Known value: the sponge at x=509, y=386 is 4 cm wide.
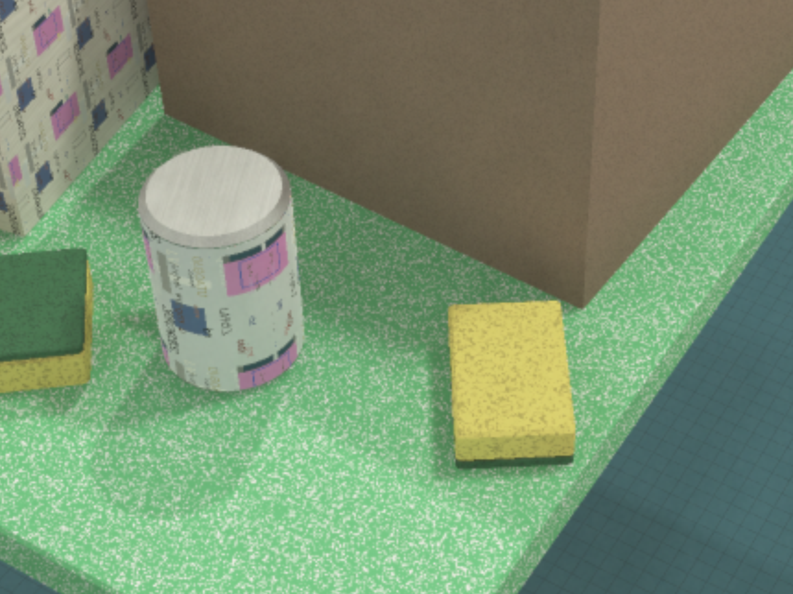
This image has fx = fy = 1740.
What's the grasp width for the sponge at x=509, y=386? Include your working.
Real size = 4.0 cm (as stated)
Answer: 4.0 cm
